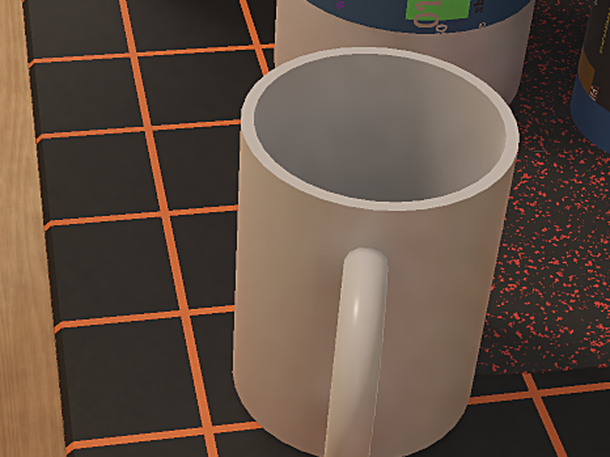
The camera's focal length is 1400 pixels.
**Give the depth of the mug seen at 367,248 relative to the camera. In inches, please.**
Somewhere near 12 inches.

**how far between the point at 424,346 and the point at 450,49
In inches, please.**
About 6 inches apart.

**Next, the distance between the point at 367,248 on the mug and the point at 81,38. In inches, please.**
That's roughly 9 inches.

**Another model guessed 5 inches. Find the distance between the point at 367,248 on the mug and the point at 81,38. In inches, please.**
Somewhere around 9 inches.

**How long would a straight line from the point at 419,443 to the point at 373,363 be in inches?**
Close to 3 inches.

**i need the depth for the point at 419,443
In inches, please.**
Estimated at 14 inches.

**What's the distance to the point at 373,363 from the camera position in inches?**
12 inches from the camera.

